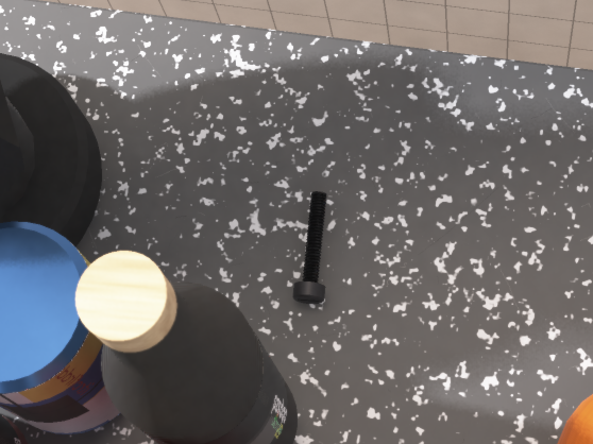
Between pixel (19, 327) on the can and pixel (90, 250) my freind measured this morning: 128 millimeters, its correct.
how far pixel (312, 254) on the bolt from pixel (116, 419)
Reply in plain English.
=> Straight line: 122 millimeters.
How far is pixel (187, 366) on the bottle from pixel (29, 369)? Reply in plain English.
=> Straight line: 103 millimeters.
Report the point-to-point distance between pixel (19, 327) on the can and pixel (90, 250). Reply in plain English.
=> From what you told me, 128 millimeters.
